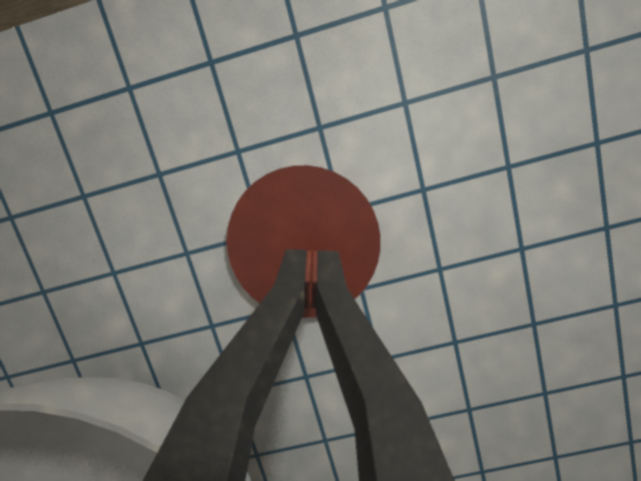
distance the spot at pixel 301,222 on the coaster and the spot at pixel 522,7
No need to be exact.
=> 0.16 metres
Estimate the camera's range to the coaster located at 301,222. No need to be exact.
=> 0.14 metres
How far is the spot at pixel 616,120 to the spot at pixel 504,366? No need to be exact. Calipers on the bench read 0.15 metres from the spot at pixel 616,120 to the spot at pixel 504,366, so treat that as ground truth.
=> 0.15 metres
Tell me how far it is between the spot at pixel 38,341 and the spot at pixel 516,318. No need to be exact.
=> 0.3 metres
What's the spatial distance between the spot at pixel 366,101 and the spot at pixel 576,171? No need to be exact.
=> 0.12 metres
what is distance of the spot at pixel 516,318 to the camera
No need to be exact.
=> 0.15 metres
